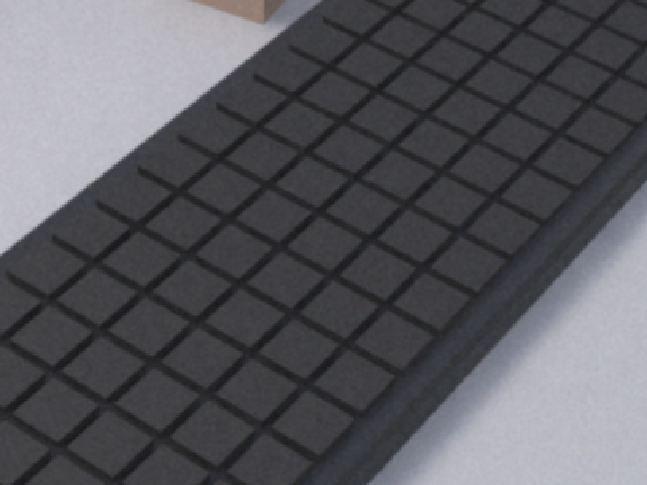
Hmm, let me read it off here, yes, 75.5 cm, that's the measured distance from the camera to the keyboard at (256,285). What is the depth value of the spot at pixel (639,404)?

The camera is 74.7 cm from the spot at pixel (639,404).

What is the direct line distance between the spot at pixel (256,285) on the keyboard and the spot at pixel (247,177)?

6.9 cm

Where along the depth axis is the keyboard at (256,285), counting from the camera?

The stated value is 75.5 cm.

